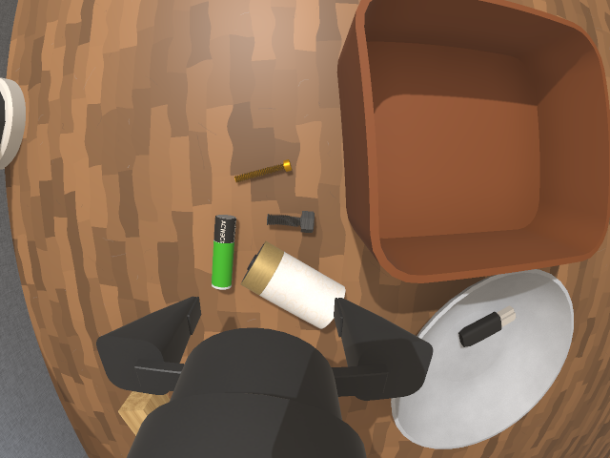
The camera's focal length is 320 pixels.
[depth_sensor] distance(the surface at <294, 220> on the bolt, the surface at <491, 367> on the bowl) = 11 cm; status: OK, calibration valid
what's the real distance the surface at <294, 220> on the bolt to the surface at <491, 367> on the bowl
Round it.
11 cm
